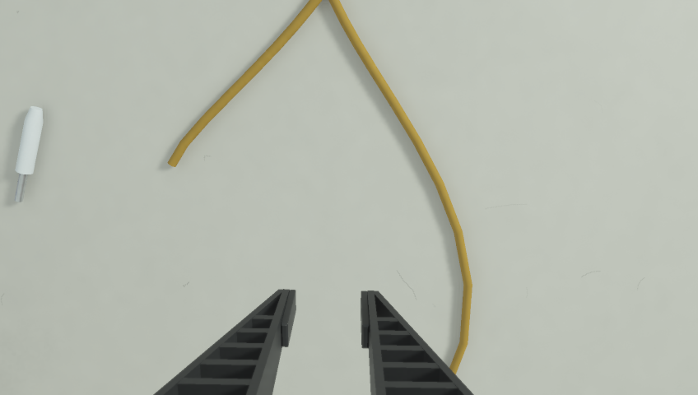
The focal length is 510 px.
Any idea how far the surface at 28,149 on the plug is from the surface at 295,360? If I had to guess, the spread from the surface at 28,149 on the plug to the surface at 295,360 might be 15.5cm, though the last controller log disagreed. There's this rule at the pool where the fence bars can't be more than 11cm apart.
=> 18.6cm.
